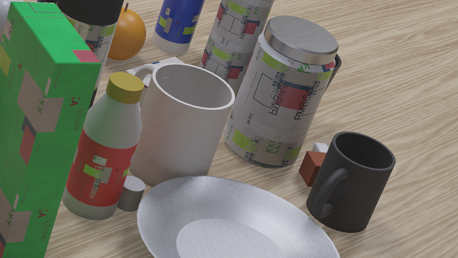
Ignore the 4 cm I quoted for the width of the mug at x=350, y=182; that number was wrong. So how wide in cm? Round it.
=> roughly 6 cm
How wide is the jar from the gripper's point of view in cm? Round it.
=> roughly 8 cm
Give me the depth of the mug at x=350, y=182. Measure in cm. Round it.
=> roughly 113 cm
